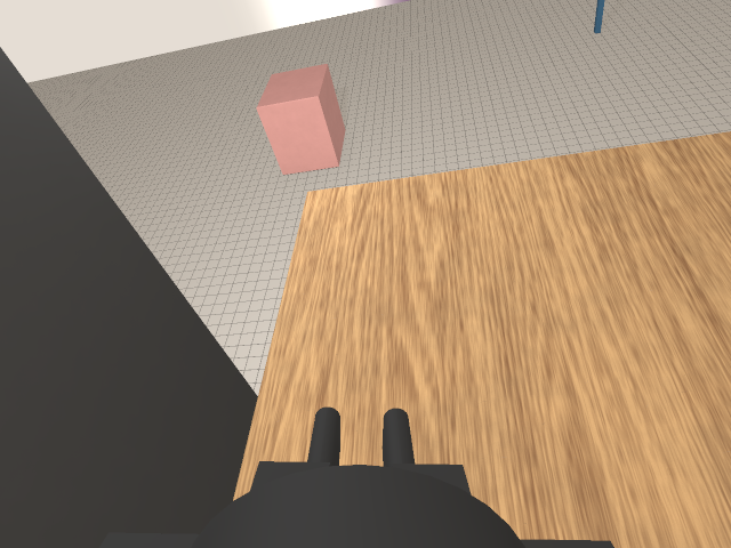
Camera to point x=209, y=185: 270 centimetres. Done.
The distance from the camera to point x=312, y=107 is 231 centimetres.
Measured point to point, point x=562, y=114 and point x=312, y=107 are 127 centimetres apart.
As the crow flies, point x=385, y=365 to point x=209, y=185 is 246 centimetres.
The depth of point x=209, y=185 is 270 centimetres.
